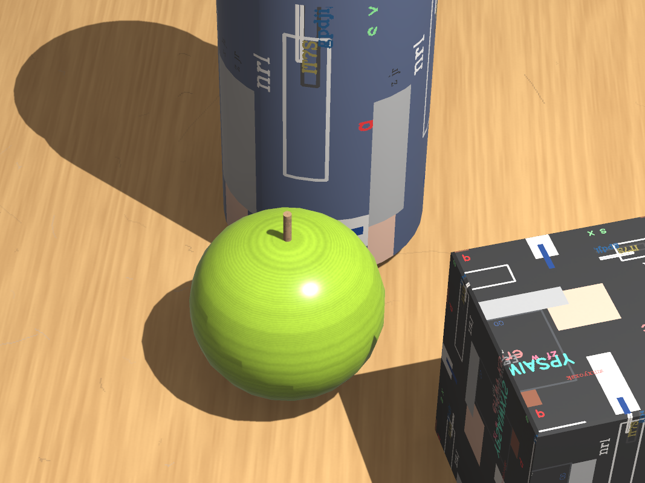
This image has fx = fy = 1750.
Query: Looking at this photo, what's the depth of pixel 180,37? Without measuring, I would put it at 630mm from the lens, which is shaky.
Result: 677mm
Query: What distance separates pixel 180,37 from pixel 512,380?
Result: 274mm
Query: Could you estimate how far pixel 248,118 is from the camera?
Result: 543mm
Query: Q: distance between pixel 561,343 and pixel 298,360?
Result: 88mm
